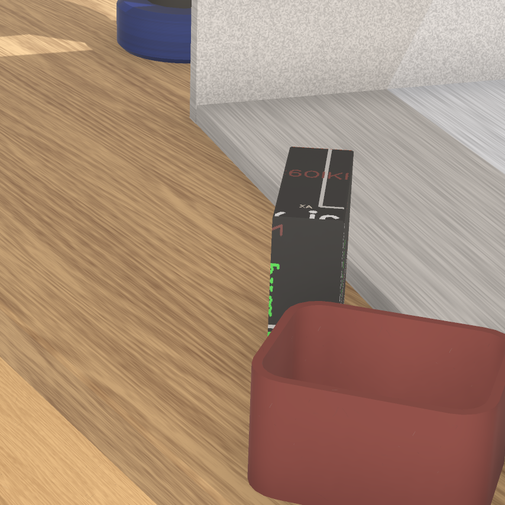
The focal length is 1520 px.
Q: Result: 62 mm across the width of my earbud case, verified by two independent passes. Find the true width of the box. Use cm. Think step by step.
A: Distance from the camera ≈ 61.3 cm
Endpoints: (271, 240), (347, 245)
Size in pixels = √((347 - 271)² + (245 - 240)²) = 76 px
Real size = distance from the camera · size in pixels / focal length = 61.3 · 76 / 1520 = 3.1 cm
